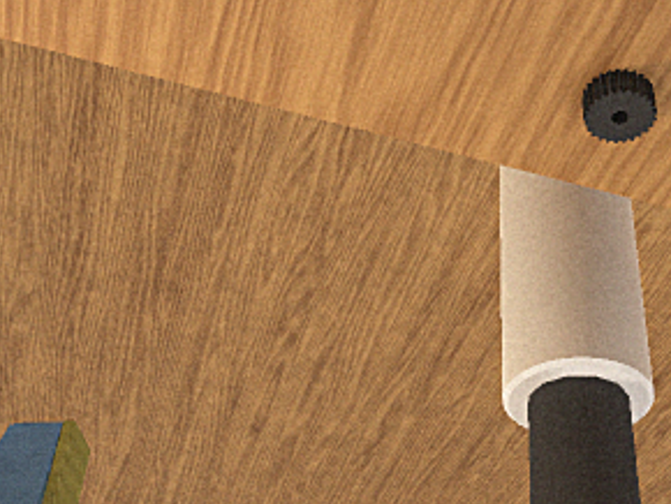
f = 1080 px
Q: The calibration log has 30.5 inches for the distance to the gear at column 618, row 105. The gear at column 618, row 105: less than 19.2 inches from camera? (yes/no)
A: No
